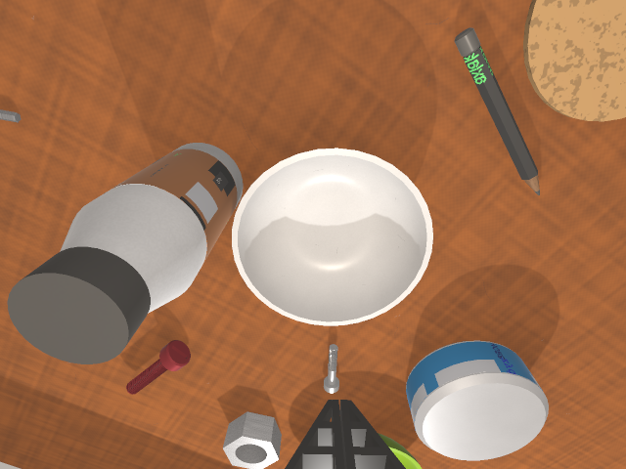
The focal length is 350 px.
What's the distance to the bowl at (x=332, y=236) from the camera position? 20 cm
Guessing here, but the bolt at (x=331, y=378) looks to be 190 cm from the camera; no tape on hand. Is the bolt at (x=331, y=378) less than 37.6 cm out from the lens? Yes
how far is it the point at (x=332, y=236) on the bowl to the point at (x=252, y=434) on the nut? 17.1 cm
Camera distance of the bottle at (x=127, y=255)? 9.8 cm
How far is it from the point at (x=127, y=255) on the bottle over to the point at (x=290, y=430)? 24.5 cm
